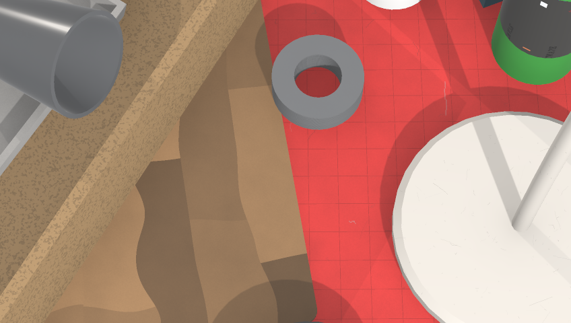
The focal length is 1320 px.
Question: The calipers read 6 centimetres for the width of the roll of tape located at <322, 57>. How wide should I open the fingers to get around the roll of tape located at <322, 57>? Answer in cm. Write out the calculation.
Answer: Actual size ≈ 6.0 cm (as stated)
No estimate is needed, so the answer is 6.0 cm.
